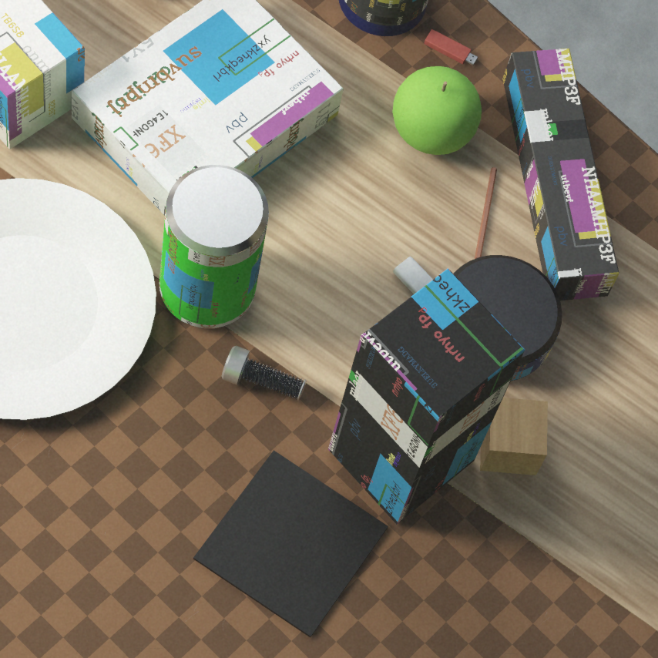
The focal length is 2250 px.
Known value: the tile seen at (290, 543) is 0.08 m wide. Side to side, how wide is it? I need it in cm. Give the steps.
Actual size = 8.0 cm (your figure)
Answer: 8.0 cm
